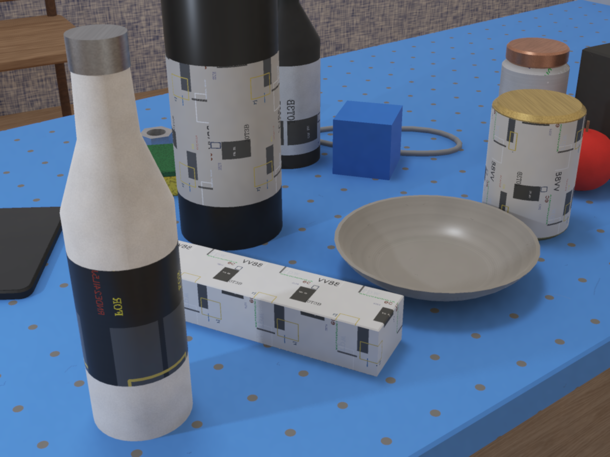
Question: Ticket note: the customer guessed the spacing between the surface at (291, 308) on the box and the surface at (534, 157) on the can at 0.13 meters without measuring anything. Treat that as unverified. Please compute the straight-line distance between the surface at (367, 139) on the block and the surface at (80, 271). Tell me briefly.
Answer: Looks like 0.409 meters.

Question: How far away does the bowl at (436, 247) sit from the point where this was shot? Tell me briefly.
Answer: I'd say 0.67 meters.

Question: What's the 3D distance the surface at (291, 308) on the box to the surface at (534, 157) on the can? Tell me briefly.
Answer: 0.246 meters or so.

